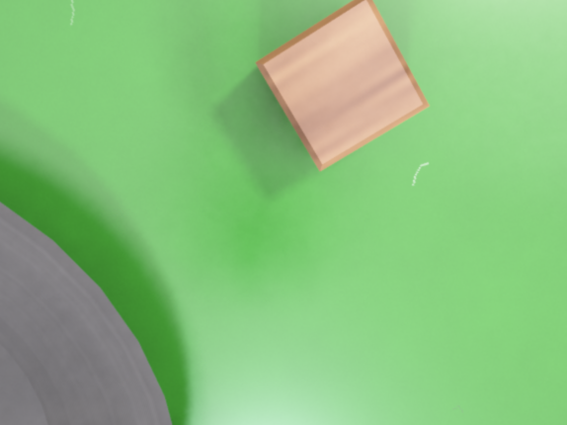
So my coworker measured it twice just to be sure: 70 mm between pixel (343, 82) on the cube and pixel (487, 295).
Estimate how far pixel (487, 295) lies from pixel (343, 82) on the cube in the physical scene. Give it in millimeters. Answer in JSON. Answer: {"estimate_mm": 70}
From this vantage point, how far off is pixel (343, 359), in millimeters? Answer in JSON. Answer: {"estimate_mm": 160}
